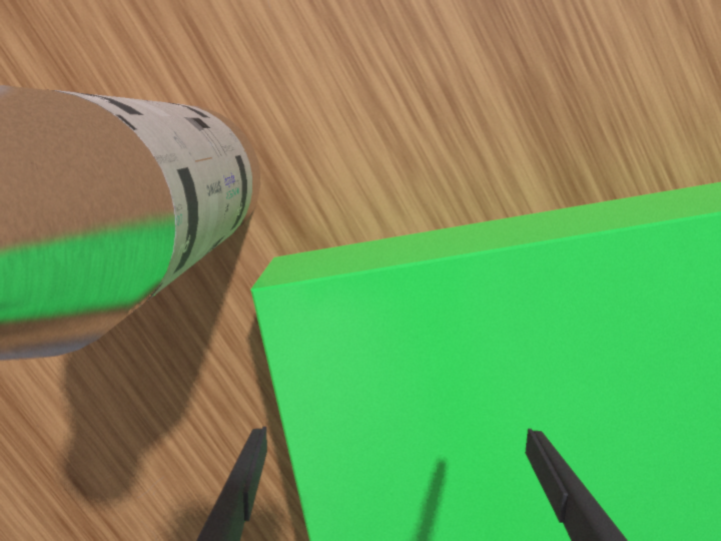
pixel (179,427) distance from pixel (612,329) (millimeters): 171
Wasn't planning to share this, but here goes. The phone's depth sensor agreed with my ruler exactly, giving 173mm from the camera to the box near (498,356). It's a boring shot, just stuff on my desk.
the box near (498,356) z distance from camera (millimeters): 173
